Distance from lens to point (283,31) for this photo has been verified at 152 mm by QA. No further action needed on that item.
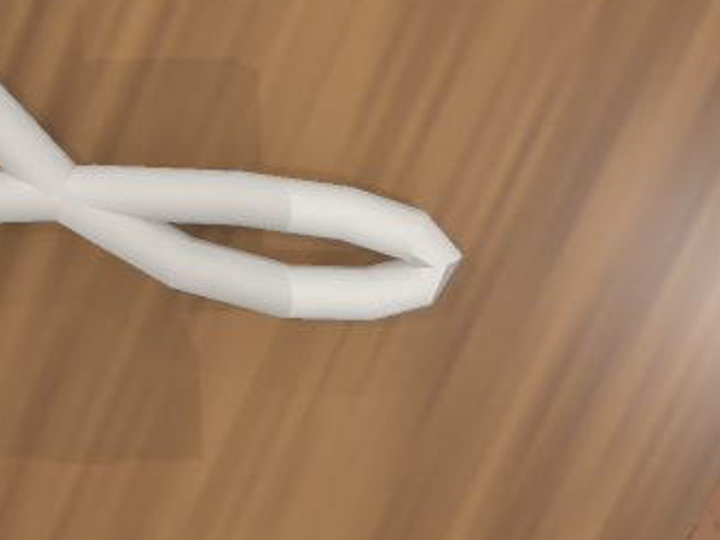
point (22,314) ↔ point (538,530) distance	82 mm
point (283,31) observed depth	152 mm
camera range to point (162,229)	152 mm
